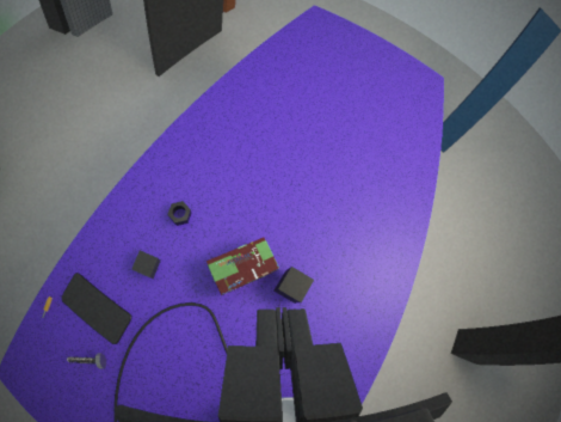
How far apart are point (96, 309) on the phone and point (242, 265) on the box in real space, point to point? ~28.2 centimeters.
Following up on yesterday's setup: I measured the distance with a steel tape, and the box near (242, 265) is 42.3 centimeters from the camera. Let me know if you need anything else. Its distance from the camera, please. 42.3 centimeters.
